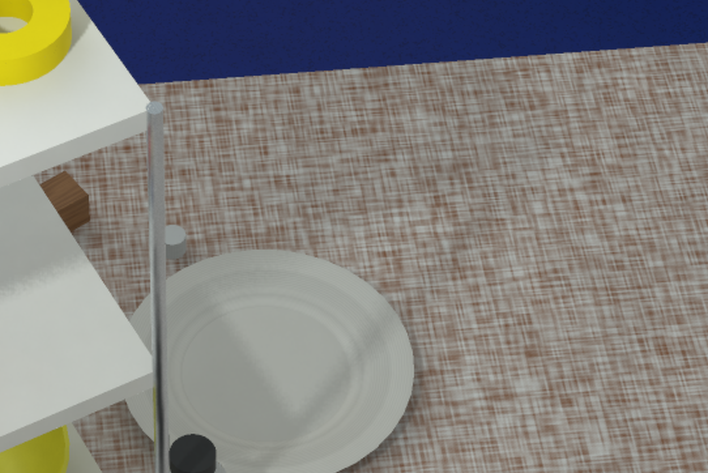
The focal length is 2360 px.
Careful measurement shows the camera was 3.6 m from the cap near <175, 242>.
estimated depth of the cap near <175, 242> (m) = 3.6
